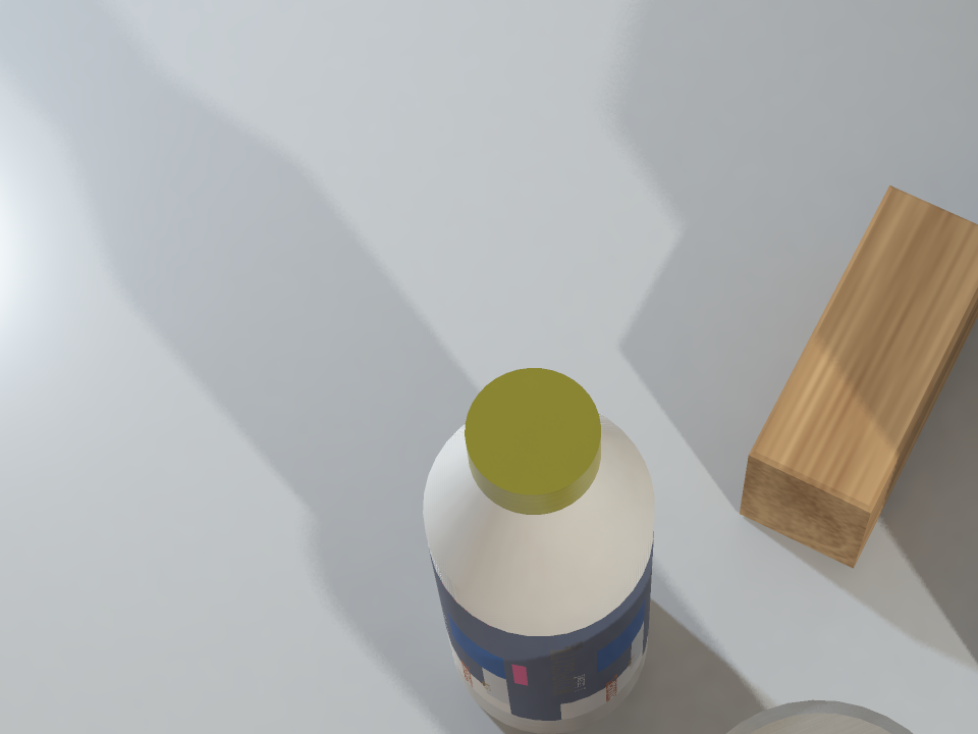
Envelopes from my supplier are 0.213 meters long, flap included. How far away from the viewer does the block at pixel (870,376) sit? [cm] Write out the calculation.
Physical size ≈ 3.8 cm
Endpoints: (807, 343), (933, 405)
Apparent size = √((933 - 807)² + (405 - 343)²) = 140 px
Focal length ≈ 2340 px
Distance = focal length · physical size / apparent size = 2340 · 3.8 / 140 = 63.5 cm
